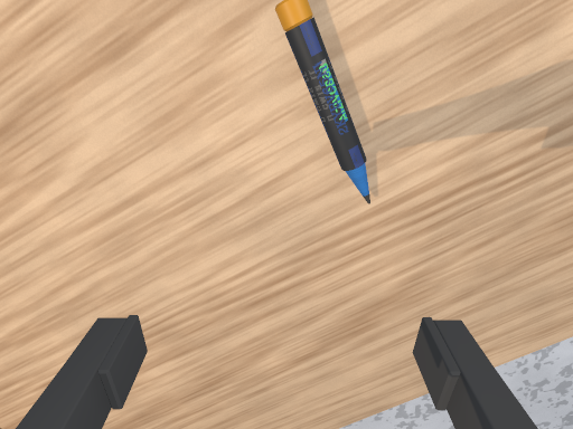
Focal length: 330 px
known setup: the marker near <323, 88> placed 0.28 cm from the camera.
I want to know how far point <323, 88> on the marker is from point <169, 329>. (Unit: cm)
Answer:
about 18.5 cm
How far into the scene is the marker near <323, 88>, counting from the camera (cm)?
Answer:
Roughly 14.9 cm. The 0.28 cm figure must have the wrong number or unit.
